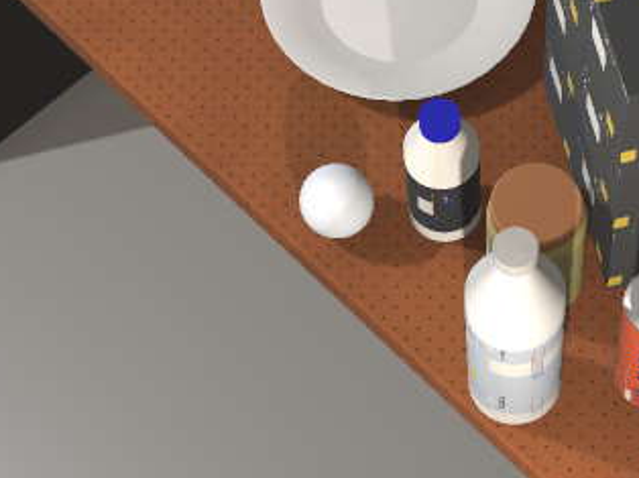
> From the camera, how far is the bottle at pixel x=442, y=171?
roughly 1.46 m
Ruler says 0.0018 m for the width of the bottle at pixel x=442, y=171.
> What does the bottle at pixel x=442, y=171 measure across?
That 0.0018 m doesn't fit this picture. I'd estimate 0.05 m.
